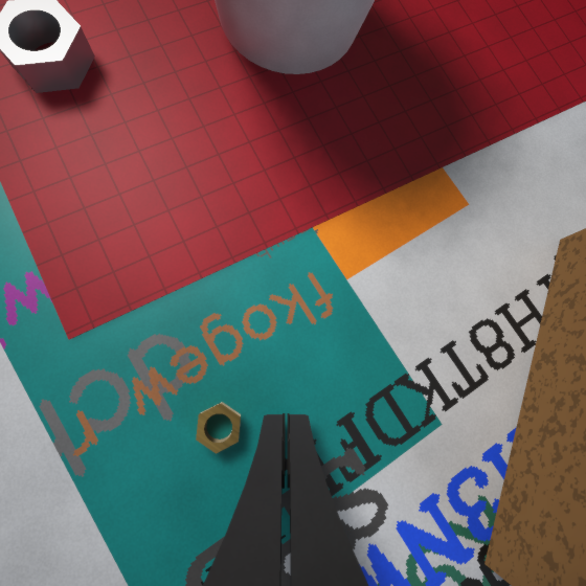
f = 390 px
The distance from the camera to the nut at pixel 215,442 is 12 centimeters.
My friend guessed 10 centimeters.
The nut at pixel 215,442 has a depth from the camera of 12 centimeters.
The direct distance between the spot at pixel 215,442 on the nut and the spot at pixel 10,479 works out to 6 centimeters.
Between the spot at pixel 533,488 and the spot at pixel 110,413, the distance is 13 centimeters.
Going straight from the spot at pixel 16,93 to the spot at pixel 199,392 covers 13 centimeters.
